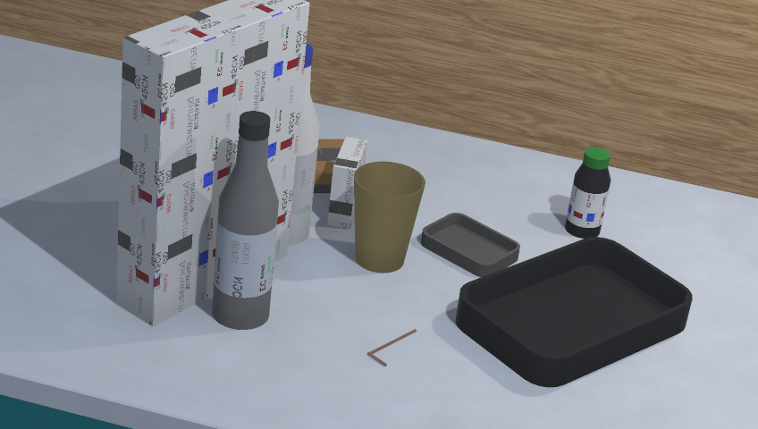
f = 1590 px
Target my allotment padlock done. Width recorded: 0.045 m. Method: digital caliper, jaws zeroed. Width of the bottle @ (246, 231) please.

Probably around 0.06 m.

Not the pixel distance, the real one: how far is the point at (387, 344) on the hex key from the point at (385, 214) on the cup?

Around 0.15 m.

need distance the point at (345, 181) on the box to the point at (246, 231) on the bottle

Approximately 0.25 m.

